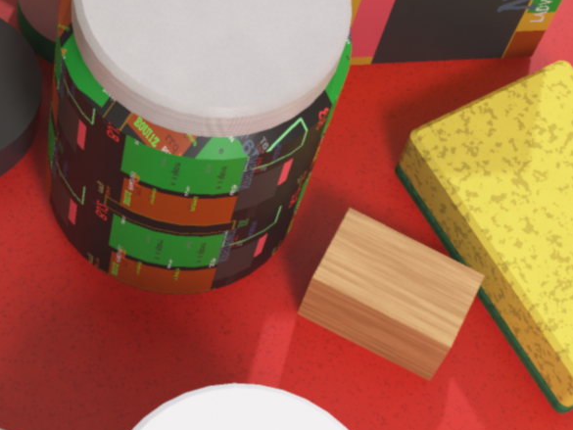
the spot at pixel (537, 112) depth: 61 centimeters.
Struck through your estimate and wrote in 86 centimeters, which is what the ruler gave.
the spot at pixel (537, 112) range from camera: 86 centimeters.
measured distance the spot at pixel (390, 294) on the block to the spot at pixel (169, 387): 11 centimeters.
